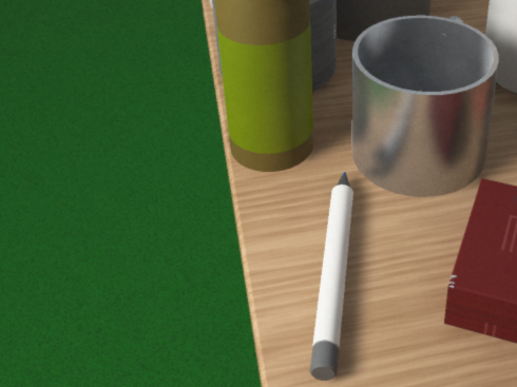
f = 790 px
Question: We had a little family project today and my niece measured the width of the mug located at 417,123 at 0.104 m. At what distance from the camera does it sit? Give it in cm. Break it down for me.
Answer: Actual size ≈ 10.4 cm (as stated)
Edge pixels: (352, 106), (492, 106)
Size in pixels = 492 - 352 = 140 px
Depth = focal length × actual size / size in pixels = 790 × 10.4 / 140 = 58.7 cm
